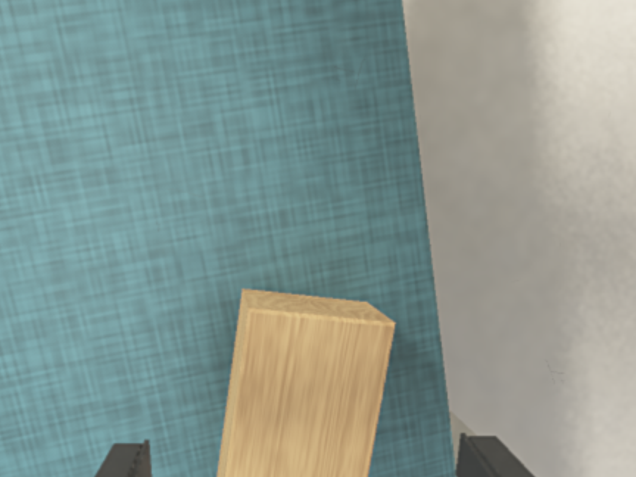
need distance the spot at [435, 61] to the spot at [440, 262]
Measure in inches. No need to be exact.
roughly 8 inches
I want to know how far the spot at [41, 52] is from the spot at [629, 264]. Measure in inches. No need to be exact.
roughly 12 inches
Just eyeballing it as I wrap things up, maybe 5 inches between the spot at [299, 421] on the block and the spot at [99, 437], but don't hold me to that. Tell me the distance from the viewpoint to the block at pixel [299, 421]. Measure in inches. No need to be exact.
roughly 5 inches
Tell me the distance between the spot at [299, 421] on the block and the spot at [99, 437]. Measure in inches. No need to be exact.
roughly 3 inches
